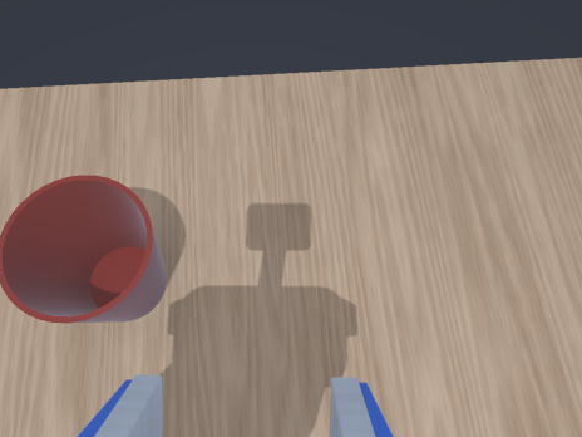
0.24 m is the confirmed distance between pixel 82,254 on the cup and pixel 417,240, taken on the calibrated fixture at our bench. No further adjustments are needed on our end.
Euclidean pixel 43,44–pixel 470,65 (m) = 1.19
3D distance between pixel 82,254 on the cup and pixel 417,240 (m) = 0.24
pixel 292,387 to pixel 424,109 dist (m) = 0.25
